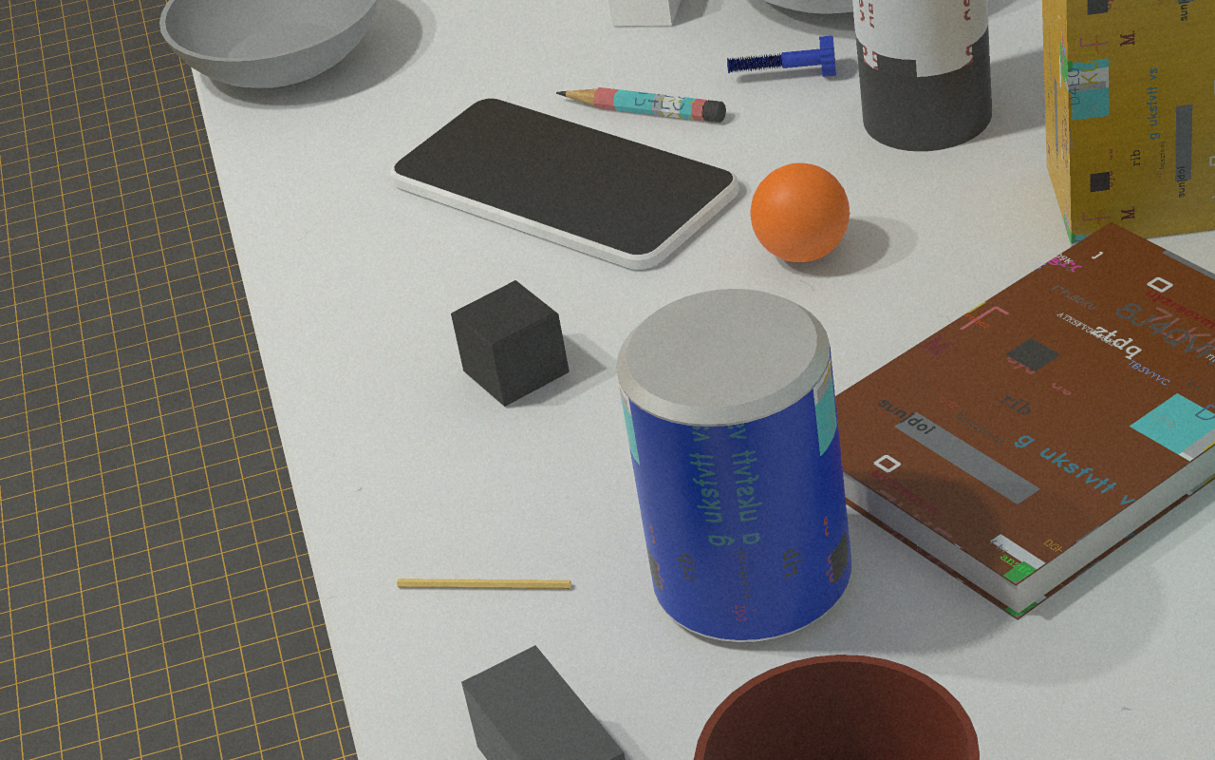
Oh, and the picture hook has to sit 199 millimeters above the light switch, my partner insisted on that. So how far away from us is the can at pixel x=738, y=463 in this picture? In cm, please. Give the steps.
Real size ≈ 7.2 cm
Endpoints: (636, 482), (840, 448)
Size in pixels = √((840 − 636)² + (482 − 448)²) = 207 px
Focal length ≈ 2400 px
Depth = focal length × real size ÷ size in pixels = 2400 × 7.2 ÷ 207 = 83.5 cm
